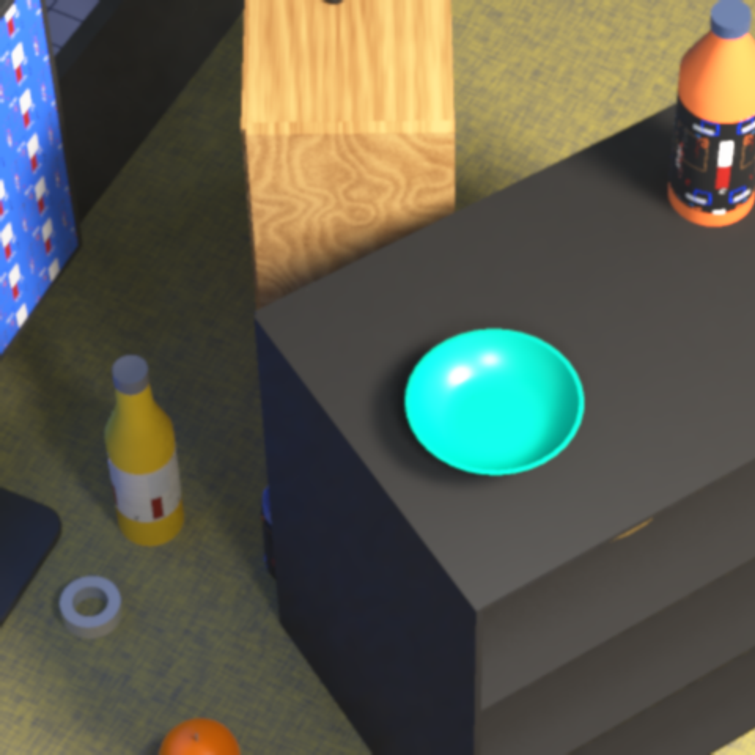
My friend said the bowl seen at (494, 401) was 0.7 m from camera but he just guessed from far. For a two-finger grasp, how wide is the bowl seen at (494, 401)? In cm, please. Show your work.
Depth ≈ 226.6 cm
Opposite edges: (406, 401), (582, 401)
Span in pixels = 582 - 406 = 176 px
Focal length ≈ 3040 px
Actual span = depth × span in pixels / focal length = 226.6 × 176 / 3040 = 13.1 cm
